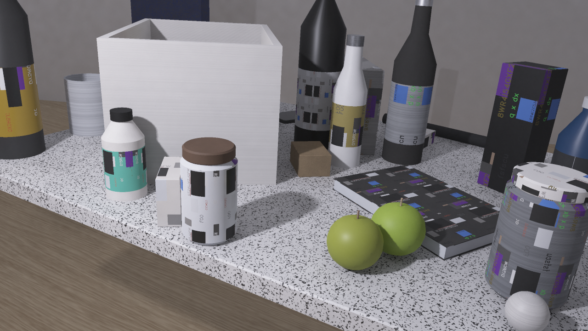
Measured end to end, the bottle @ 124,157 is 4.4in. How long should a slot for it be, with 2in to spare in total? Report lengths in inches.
6.4in
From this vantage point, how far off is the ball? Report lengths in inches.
~14.7in
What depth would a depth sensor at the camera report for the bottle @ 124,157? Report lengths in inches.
~21.8in
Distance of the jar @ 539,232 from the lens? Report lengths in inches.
~15.4in
